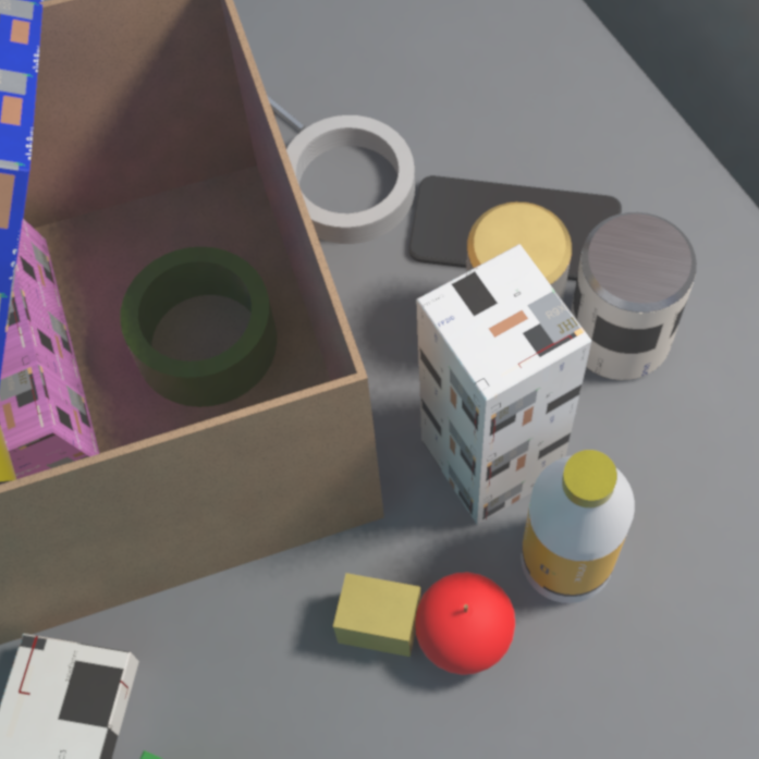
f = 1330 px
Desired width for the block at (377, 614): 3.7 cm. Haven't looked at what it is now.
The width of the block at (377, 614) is 4.7 cm.
